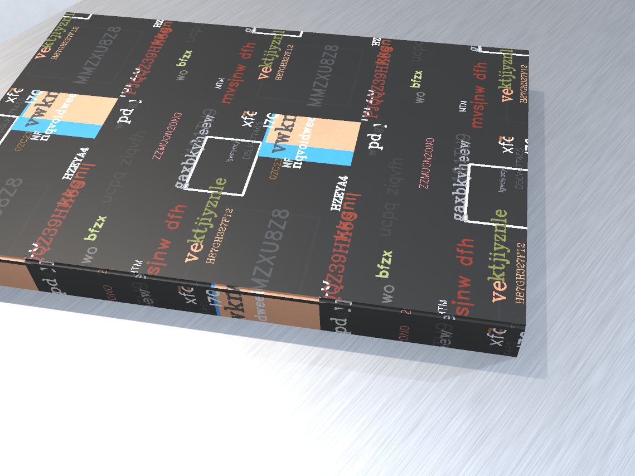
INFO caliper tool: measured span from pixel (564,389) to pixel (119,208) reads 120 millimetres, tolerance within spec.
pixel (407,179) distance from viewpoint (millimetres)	201
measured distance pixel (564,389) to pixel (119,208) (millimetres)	120
